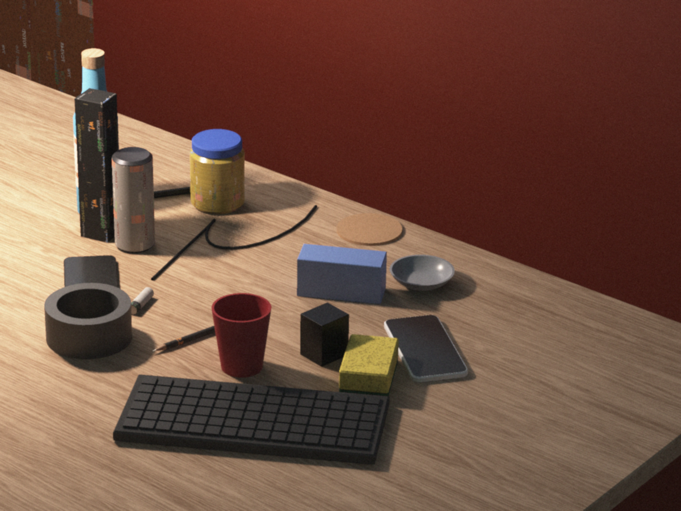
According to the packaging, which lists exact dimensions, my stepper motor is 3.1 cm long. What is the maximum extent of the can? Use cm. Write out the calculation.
Depth ≈ 295.1 cm
Edges: (132, 147), (135, 252)
Size in pixels = √((135 − 132)² + (252 − 147)²) = 105 px
Focal length ≈ 2250 px
True size = depth × size in pixels / focal length = 295.1 × 105 / 2250 = 13.8 cm
